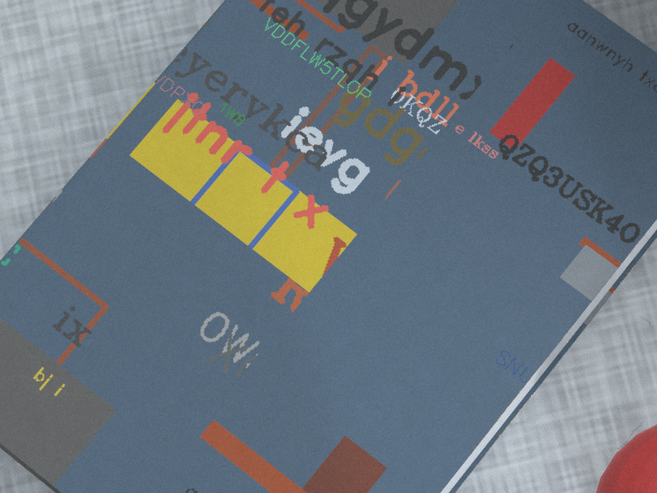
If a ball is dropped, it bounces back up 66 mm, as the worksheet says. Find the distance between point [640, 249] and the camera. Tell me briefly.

Close to 748 mm.

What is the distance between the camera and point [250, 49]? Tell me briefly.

It's about 744 mm away.

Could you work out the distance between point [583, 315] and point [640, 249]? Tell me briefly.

33 mm or so.

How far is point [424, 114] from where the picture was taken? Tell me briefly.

Its depth is about 734 mm.

